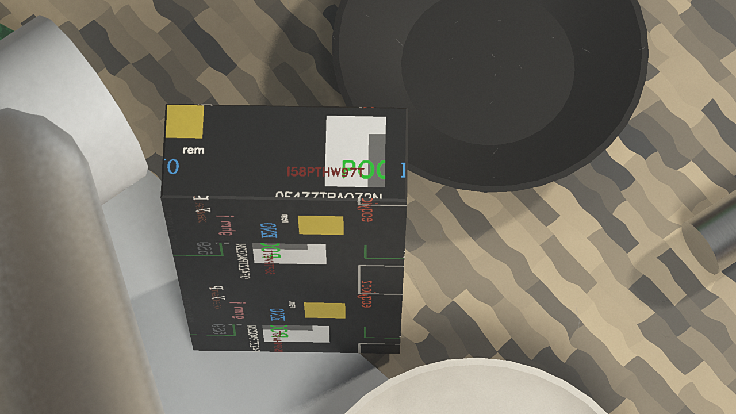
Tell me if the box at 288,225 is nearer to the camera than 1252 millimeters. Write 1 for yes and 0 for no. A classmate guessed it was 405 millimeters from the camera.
1

